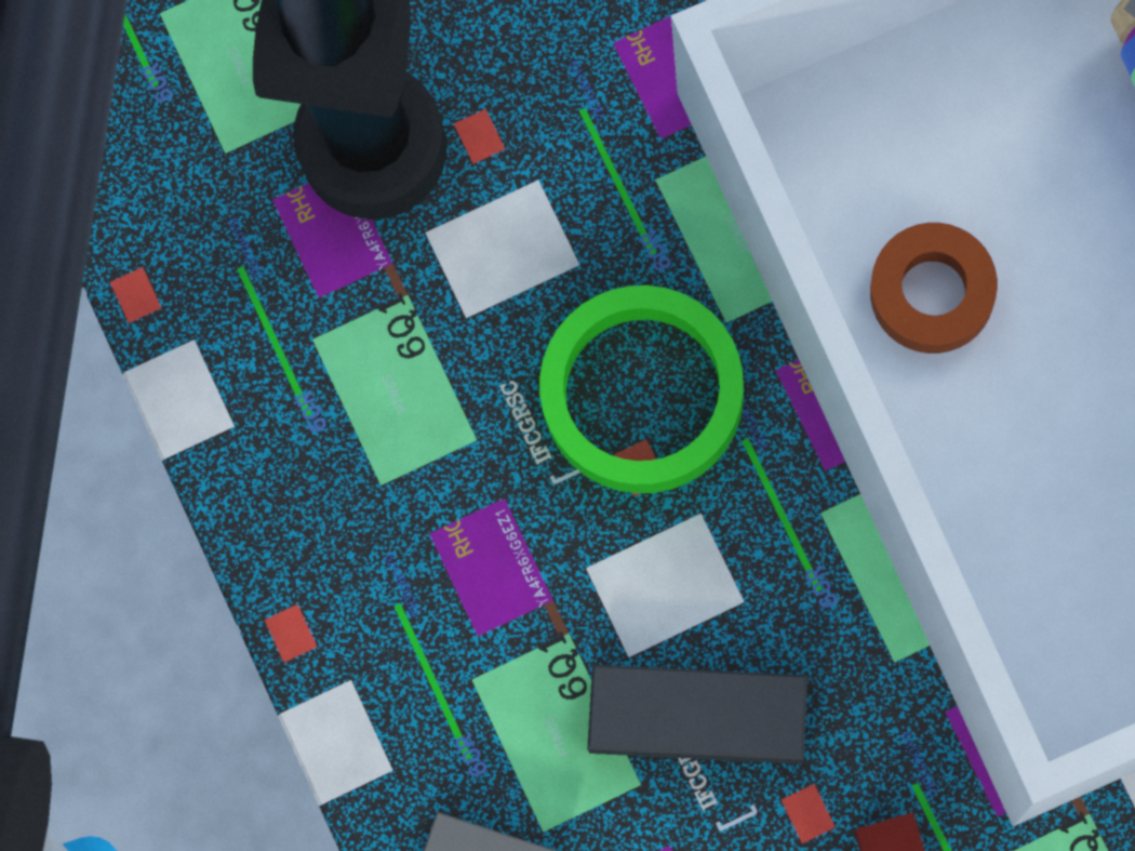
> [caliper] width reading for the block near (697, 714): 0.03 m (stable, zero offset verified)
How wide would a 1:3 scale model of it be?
0.01 m
